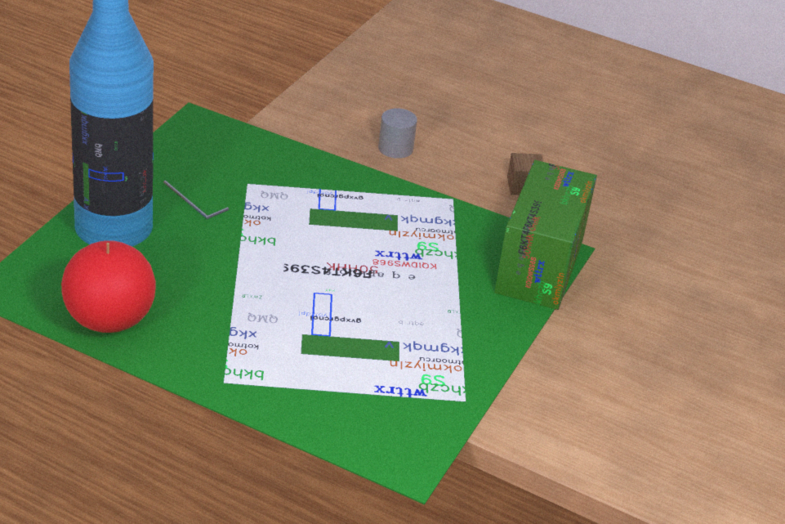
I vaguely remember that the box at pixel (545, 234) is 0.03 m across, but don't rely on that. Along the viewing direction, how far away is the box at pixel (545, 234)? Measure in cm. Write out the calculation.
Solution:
True size ≈ 7.3 cm
Edges: (507, 224), (581, 243)
Apparent size = √((581 − 507)² + (243 − 224)²) = 76 px
Focal length ≈ 1540 px
Depth = focal length × true size ÷ apparent size = 1540 × 7.3 ÷ 76 = 147.9 cm
